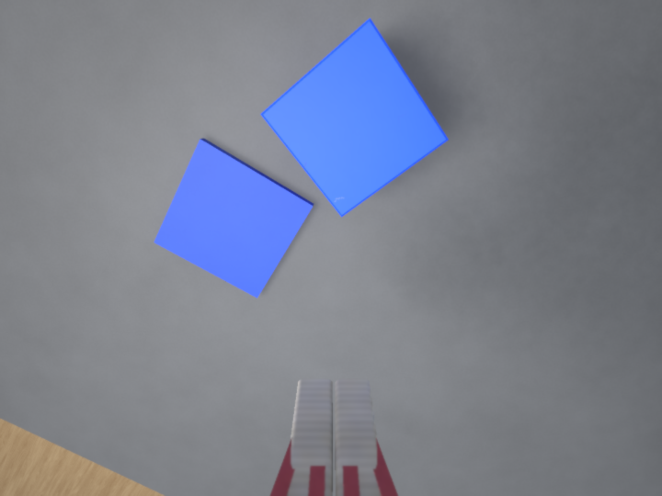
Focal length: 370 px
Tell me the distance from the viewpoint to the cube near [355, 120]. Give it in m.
0.114 meters
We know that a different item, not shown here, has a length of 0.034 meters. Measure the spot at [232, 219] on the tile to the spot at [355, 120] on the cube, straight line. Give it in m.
0.079 meters
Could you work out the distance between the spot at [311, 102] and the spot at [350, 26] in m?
0.051 meters
